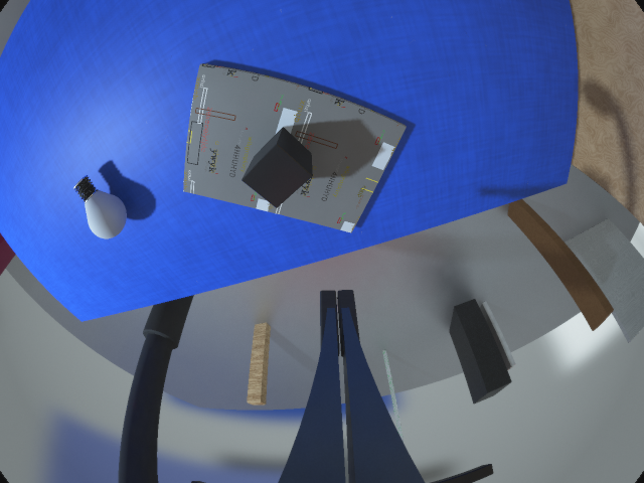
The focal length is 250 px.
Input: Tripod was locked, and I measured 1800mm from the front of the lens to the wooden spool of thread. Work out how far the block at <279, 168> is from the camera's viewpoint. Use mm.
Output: 174mm
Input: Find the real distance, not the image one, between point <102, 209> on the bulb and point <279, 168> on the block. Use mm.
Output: 222mm
